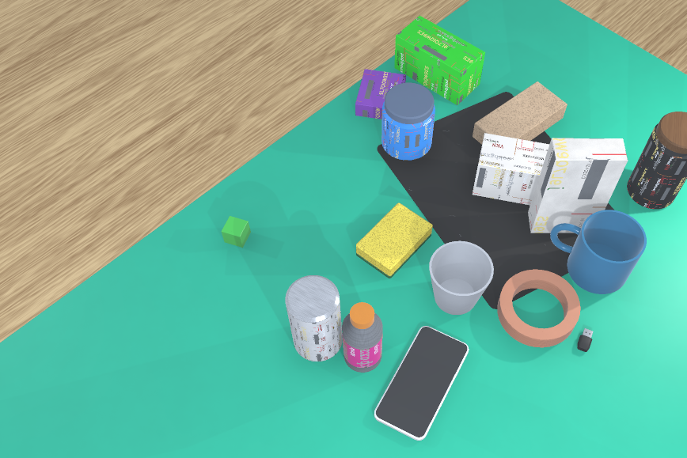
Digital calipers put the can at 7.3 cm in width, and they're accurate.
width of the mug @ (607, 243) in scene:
13.2 cm
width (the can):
7.3 cm
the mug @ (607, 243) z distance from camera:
123.9 cm
